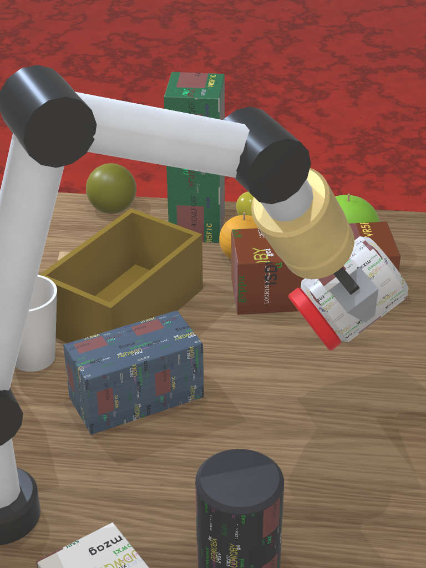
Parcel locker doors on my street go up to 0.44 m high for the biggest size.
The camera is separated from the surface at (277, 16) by 4.22 m.
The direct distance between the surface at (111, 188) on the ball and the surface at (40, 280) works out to 0.26 m.
